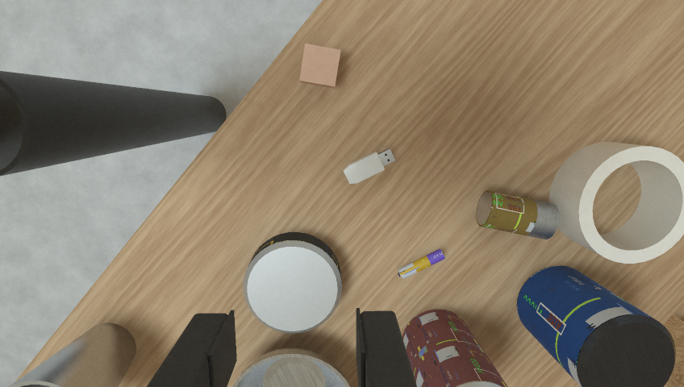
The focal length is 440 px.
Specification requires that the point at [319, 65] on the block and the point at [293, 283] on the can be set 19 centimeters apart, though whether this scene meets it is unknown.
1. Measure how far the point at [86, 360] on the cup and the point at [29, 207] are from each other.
97.9 centimeters
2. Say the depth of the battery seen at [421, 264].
40.3 centimeters
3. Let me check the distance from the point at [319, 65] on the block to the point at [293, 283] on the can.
18.1 centimeters
